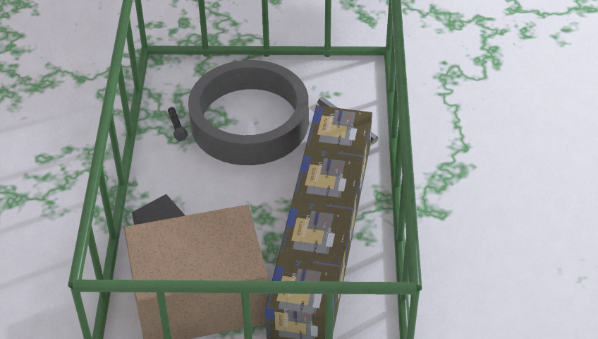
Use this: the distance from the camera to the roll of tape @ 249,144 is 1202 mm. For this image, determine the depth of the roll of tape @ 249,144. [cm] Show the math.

Depth = 120.2 cm (as stated)
Answer: 120.2 cm
